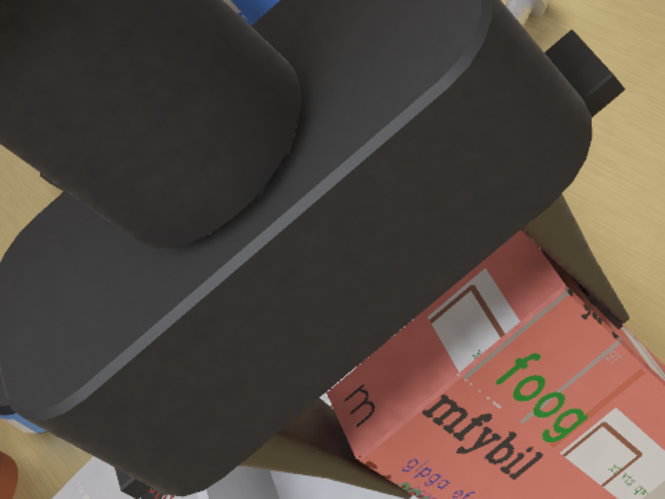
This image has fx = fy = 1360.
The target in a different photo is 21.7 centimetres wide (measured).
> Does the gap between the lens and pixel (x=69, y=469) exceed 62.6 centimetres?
yep
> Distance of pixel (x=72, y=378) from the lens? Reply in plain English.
The depth is 24.6 centimetres.
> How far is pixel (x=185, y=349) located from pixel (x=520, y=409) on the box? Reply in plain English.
Straight line: 9.7 centimetres.
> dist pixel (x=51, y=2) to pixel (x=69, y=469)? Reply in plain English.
They're about 67.8 centimetres apart.
